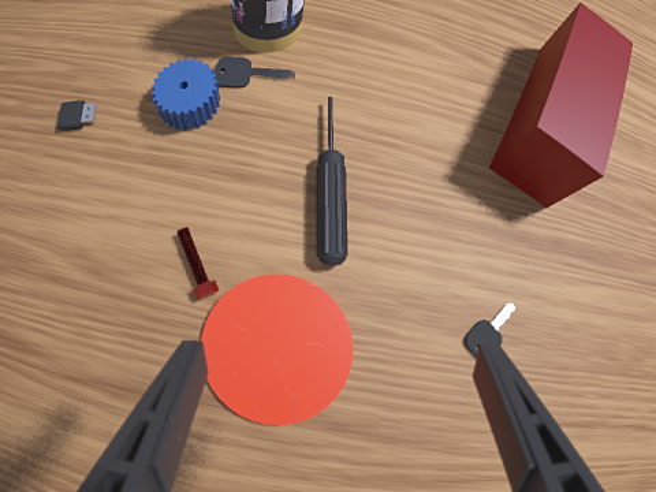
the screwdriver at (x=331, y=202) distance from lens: 27 cm
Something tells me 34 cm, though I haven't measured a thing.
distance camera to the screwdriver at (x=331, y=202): 27 cm
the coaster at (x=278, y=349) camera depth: 26 cm
